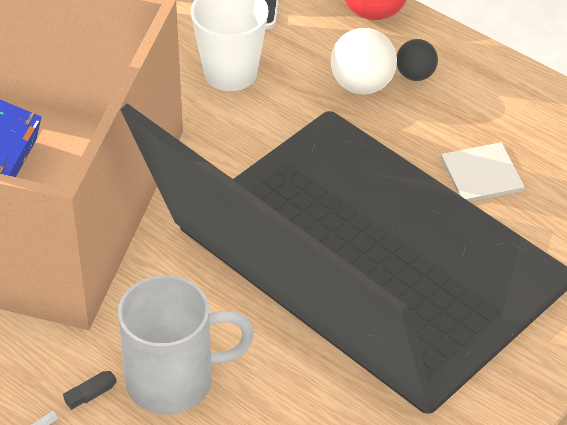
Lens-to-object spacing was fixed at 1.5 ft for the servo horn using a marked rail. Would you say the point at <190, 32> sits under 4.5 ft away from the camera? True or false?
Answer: False
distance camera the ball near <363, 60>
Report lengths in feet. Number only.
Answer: 5.2
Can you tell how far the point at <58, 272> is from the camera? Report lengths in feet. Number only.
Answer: 4.5
